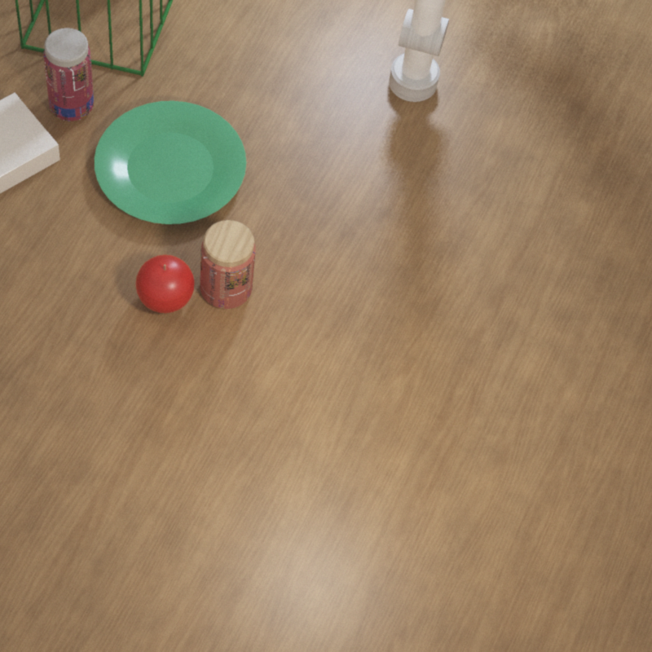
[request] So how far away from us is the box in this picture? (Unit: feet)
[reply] 6.8 feet.
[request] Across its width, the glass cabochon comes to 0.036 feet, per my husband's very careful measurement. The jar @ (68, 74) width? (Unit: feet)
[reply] 0.2 feet.
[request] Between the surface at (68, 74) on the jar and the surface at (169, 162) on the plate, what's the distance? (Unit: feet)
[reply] 0.6 feet.
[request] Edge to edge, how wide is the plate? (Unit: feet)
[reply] 0.7 feet.
